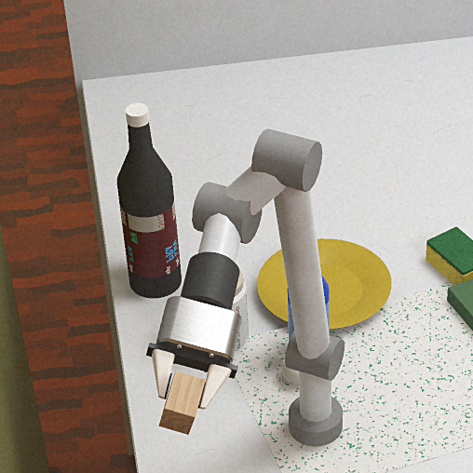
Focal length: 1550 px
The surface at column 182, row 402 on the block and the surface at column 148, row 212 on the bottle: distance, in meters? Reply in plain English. 0.64 meters
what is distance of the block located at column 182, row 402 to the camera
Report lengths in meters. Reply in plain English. The block located at column 182, row 402 sits about 1.55 meters away.
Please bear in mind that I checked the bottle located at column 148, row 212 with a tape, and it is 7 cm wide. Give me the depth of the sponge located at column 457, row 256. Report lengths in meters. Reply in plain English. That's 2.09 meters.
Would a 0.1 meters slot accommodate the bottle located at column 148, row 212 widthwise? Yep.
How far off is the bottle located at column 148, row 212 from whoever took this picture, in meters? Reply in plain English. The camera is 1.98 meters from the bottle located at column 148, row 212.
